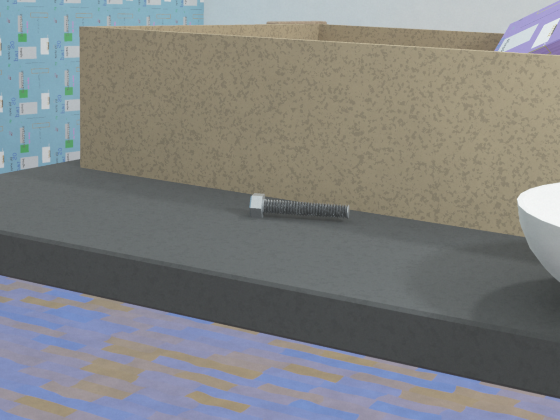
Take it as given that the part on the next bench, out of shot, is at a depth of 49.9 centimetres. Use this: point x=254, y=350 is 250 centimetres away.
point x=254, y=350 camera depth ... 250 centimetres.
